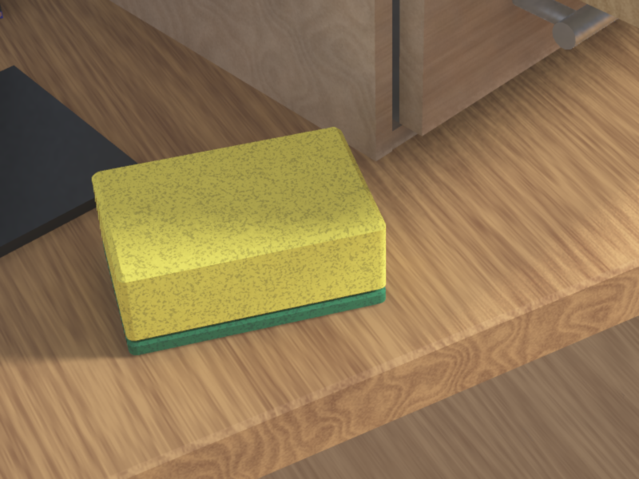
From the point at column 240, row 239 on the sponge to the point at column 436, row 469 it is 105 cm.
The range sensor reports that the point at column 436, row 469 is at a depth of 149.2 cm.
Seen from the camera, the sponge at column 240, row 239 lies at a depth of 47.8 cm.
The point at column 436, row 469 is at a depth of 149.2 cm.
